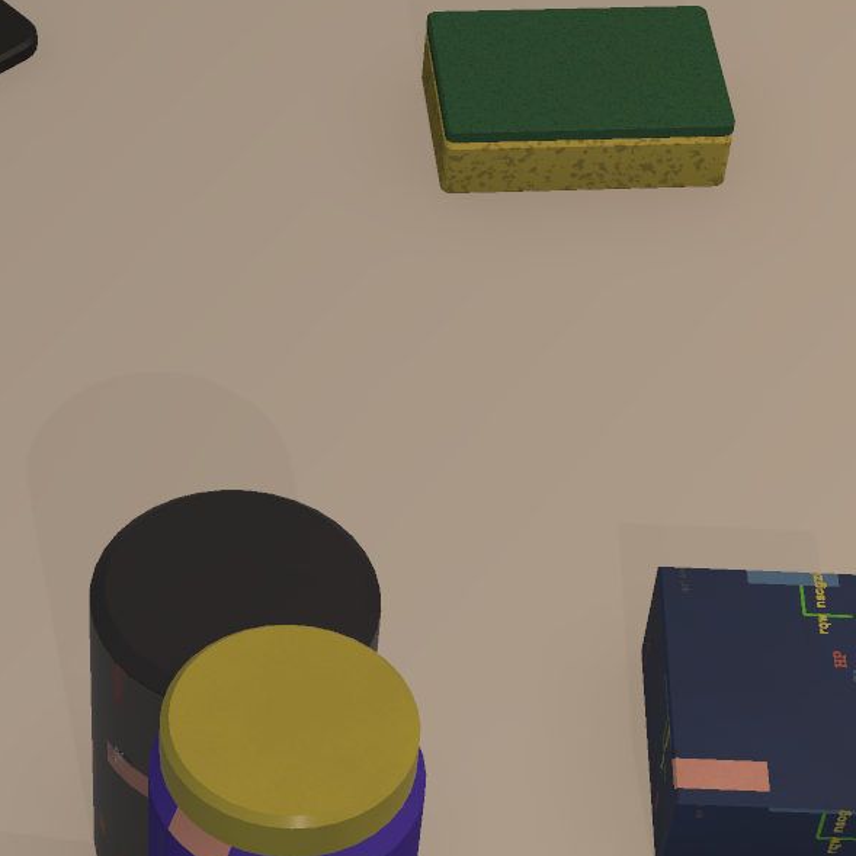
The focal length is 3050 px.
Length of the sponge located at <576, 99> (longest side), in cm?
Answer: 10.1 cm
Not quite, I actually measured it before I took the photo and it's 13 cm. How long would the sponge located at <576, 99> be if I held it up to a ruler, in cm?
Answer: 13 cm
